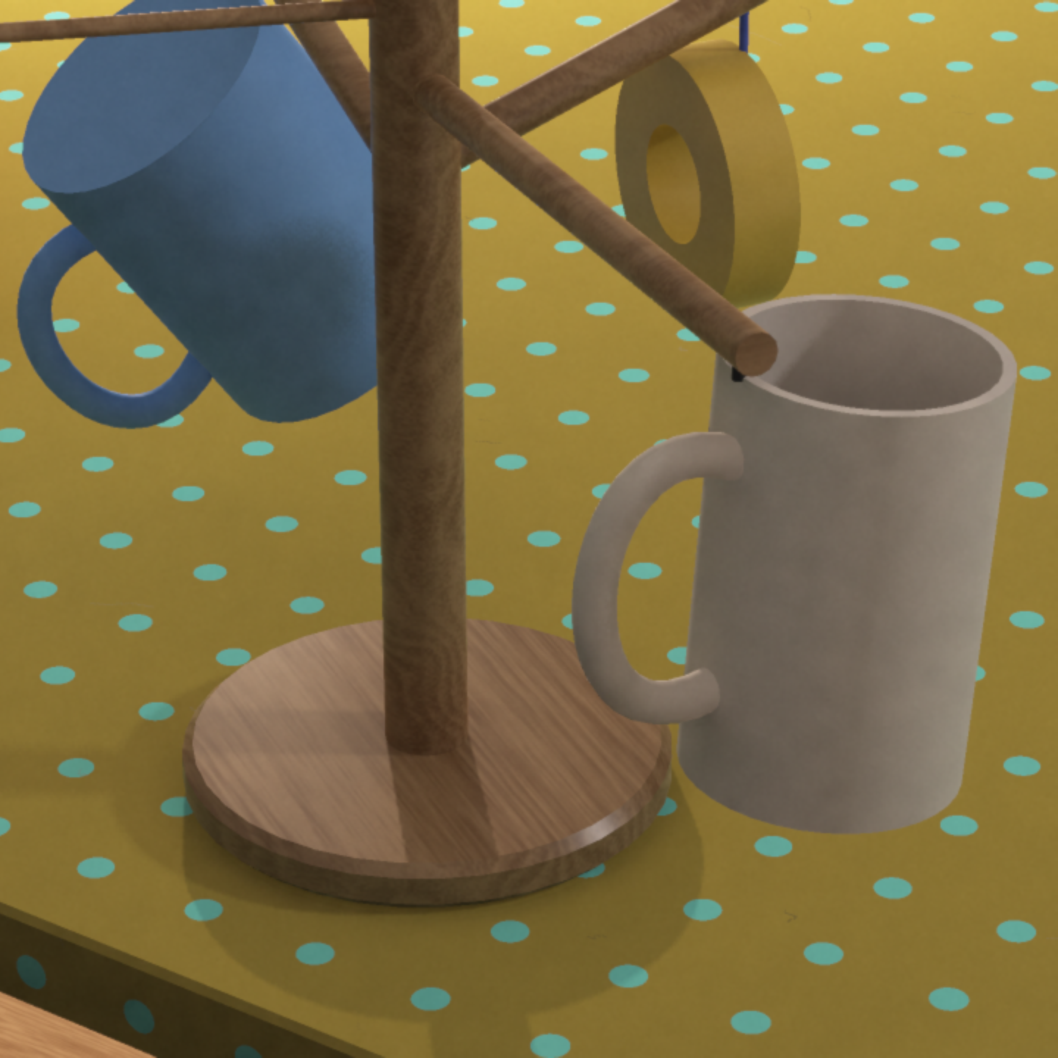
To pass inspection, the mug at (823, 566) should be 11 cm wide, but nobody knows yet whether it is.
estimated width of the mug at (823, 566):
9.4 cm
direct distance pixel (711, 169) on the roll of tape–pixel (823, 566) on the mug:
19.5 cm
